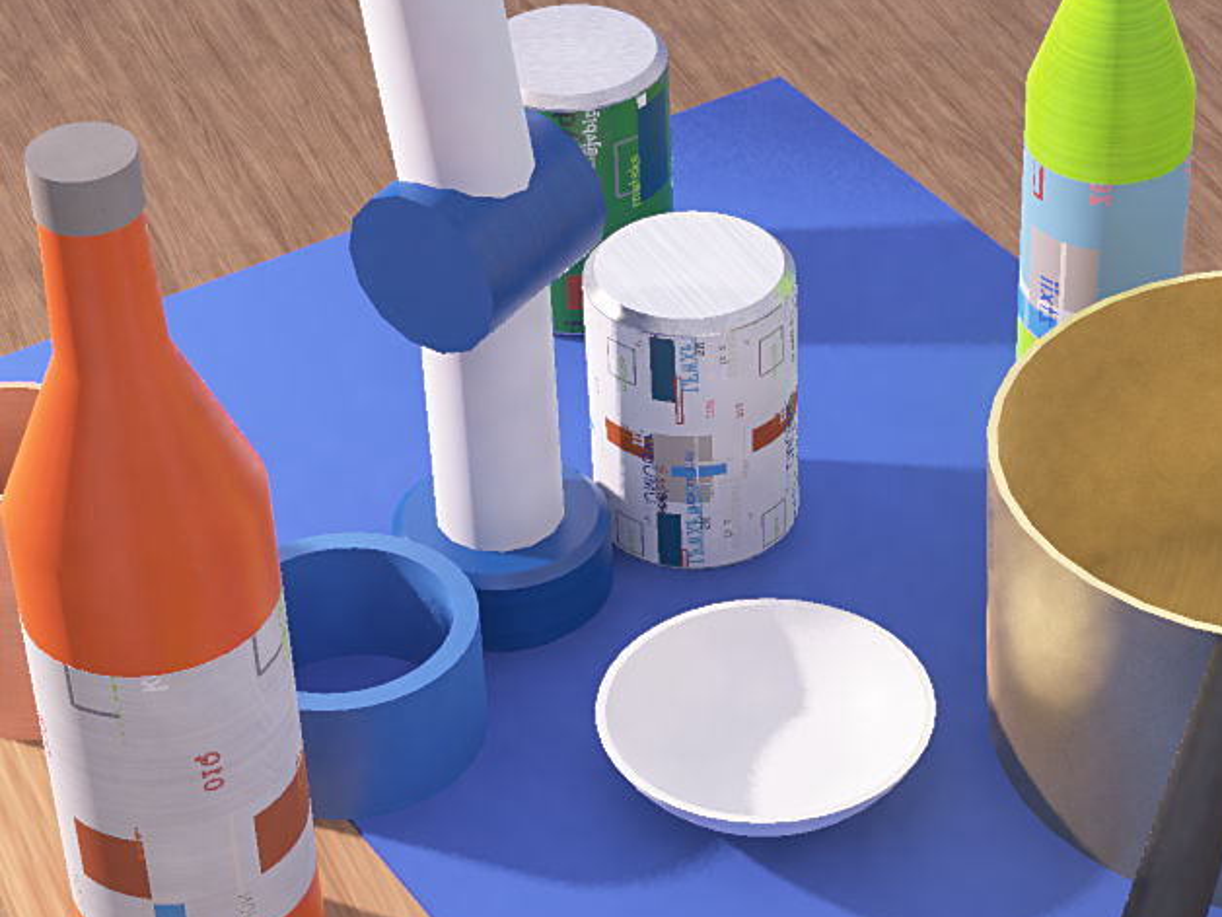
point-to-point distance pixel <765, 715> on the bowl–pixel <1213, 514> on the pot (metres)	0.19
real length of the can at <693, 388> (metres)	0.13
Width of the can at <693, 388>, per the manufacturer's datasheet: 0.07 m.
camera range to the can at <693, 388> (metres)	1.19
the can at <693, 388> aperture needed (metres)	0.07
